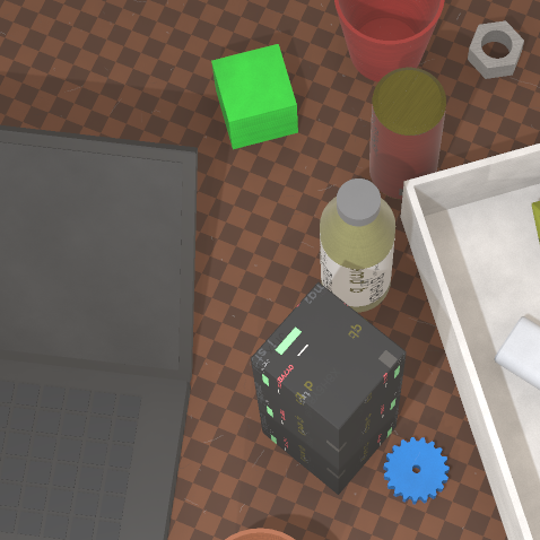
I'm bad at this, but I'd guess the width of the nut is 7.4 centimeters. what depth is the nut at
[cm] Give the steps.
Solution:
Actual size ≈ 3.9 cm
Edges: (472, 40), (517, 58)
Apparent size = √((517 − 472)² + (58 − 40)²) = 48 px
Focal length ≈ 1770 px
Depth = focal length × actual size / apparent size = 1770 × 3.9 / 48 = 143.8 cm
